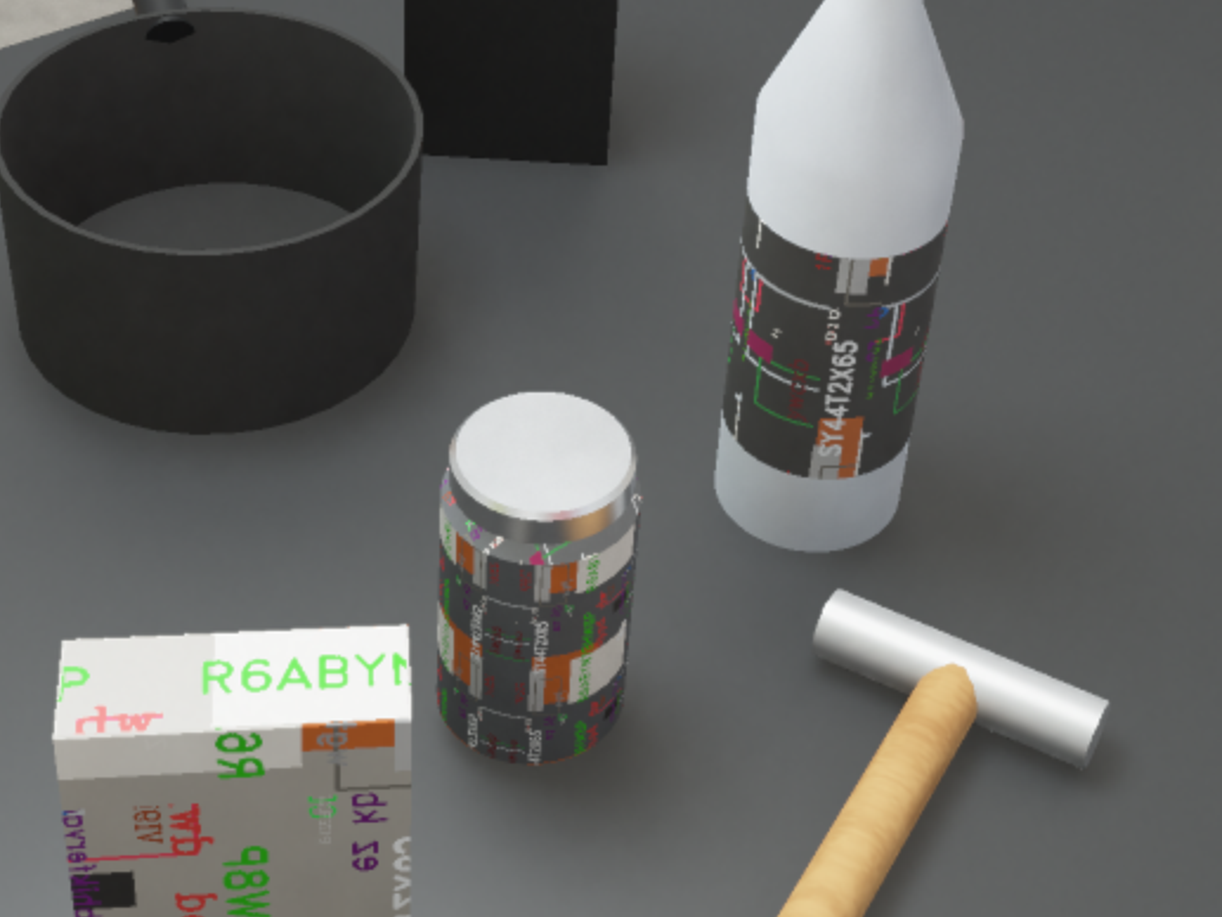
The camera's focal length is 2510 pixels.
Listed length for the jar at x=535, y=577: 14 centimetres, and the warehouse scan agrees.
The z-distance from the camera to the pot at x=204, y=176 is 118 centimetres.
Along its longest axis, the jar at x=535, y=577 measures 14 centimetres.
